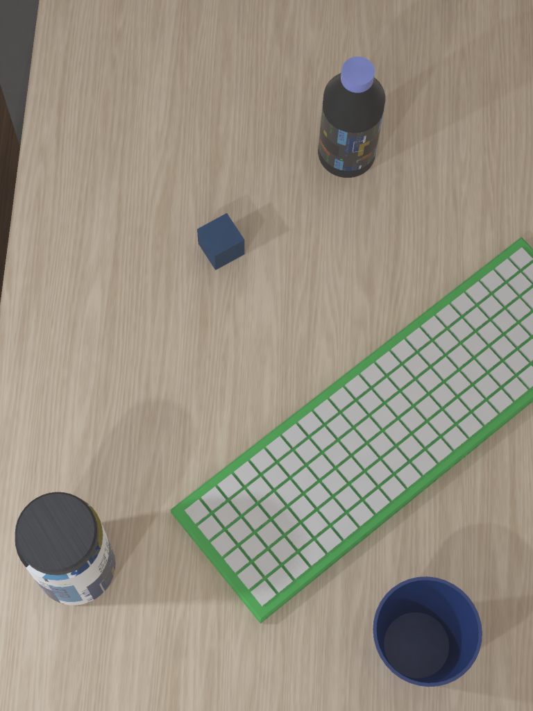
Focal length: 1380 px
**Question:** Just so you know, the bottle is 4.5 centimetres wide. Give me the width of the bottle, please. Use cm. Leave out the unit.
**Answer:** 4.5

